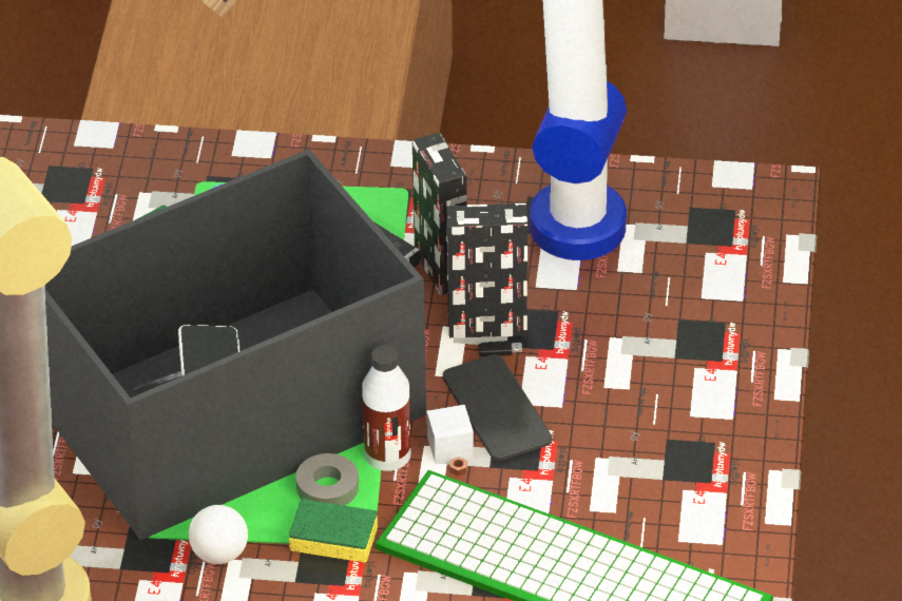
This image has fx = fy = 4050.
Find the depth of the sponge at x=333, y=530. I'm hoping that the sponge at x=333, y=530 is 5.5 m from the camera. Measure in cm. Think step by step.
Real span ≈ 9.4 cm
Edges: (293, 524), (374, 537)
Span in the image = sqrt((374 - 293)^2 + (537 - 524)^2) = 82 px
Distance from the camera = focal length * real span / span in the image = 4050 * 9.4 / 82 = 464.3 cm
